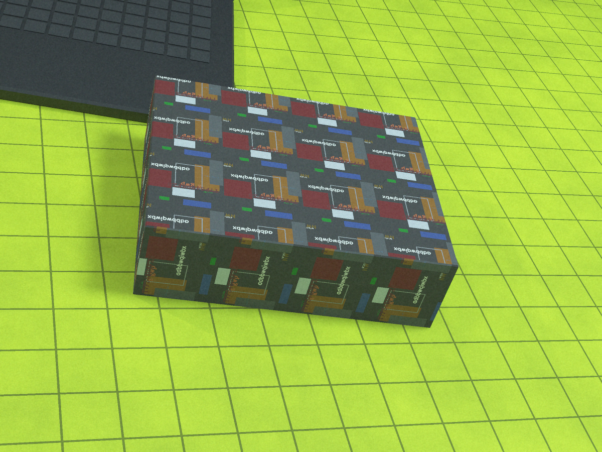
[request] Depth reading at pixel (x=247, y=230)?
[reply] Roughly 582 mm
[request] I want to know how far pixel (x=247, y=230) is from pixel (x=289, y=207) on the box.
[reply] Roughly 39 mm
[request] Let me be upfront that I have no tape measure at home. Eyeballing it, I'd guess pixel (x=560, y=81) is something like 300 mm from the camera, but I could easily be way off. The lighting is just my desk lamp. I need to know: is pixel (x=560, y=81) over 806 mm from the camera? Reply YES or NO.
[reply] YES
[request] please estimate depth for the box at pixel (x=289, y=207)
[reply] Roughly 608 mm
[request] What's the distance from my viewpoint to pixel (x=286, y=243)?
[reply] Roughly 582 mm
